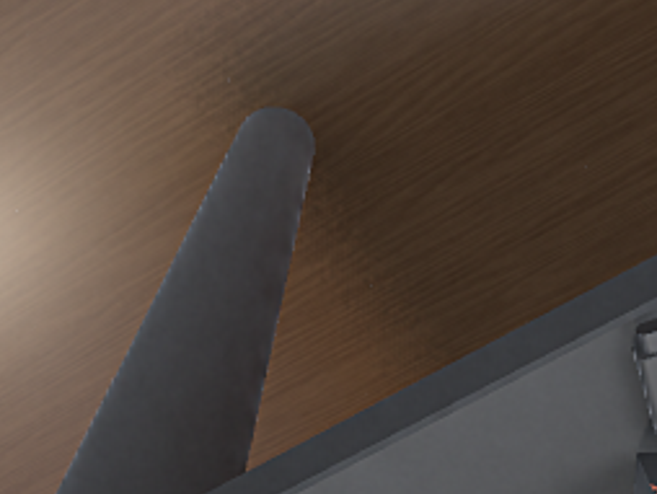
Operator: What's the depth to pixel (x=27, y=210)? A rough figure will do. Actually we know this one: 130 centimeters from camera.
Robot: 130 centimeters from the camera.
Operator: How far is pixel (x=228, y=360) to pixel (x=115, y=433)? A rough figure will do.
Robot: Straight line: 11 centimeters.
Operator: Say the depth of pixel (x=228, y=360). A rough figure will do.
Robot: Depth: 64 centimeters.
